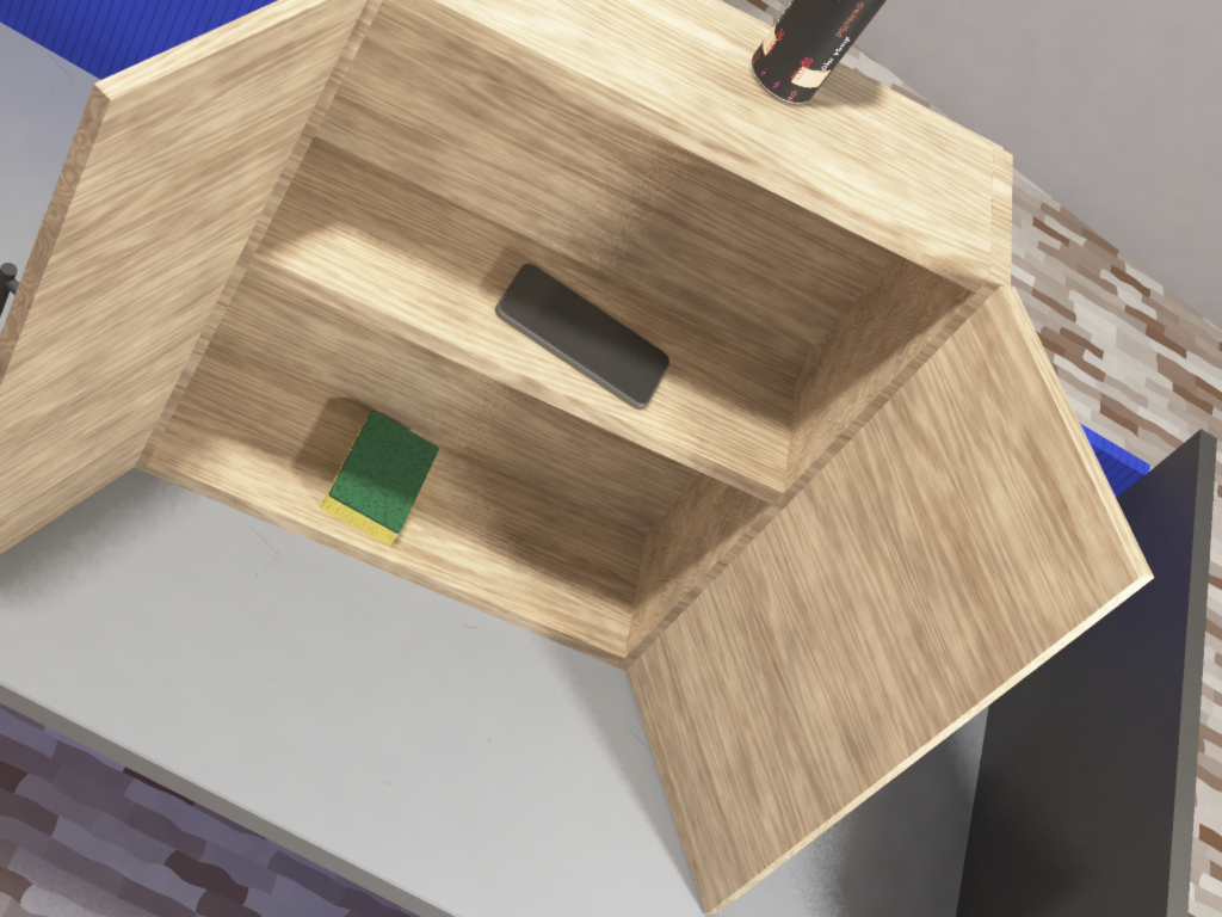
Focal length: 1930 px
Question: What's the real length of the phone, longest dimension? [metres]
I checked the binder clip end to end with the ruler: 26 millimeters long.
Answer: 0.15 meters

